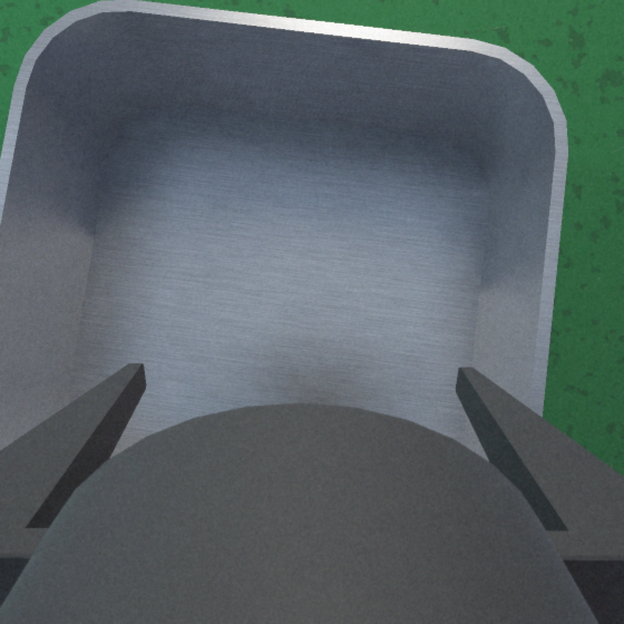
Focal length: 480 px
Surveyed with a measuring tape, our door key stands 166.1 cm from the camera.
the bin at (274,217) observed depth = 27.2 cm
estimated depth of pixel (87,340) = 26.8 cm
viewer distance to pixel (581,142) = 27.5 cm
